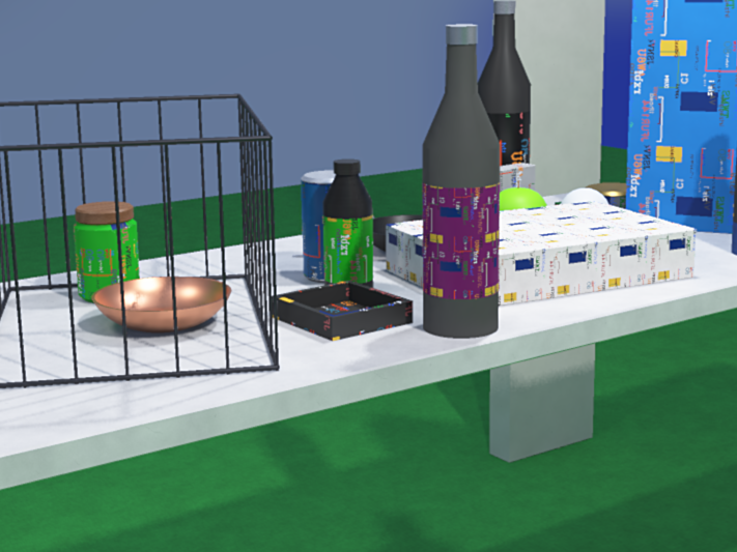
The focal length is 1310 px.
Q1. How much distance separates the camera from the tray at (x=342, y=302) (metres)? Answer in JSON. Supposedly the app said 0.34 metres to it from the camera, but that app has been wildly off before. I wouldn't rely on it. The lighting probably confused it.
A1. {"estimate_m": 1.41}

